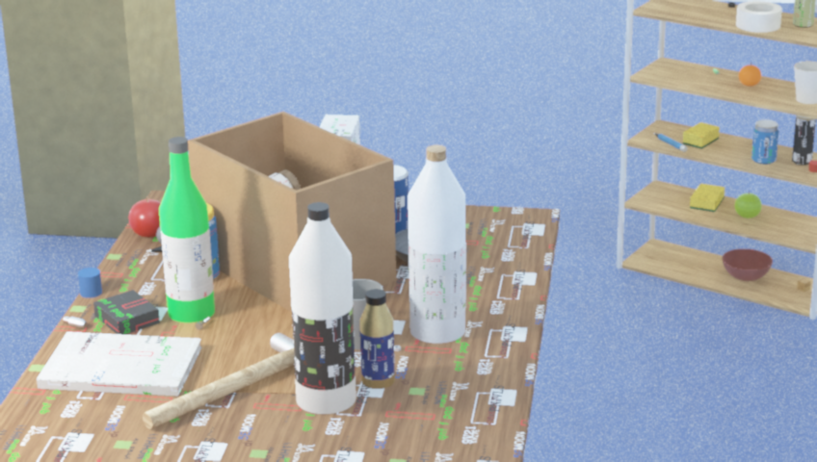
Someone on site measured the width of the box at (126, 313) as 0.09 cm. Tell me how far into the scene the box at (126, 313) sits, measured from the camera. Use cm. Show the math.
0.09 cm can't be right, so I'll go by the picture.
True size ~ 8.6 cm
Opposite edges: (100, 321), (151, 305)
Size in pixels = sqrt((151 - 100)**2 + (321 - 305)**2) = 53 px
Focal length ~ 1680 px
Distance from the camera = focal length * true size / size in pixels = 1680 * 8.6 / 53 = 272.6 cm
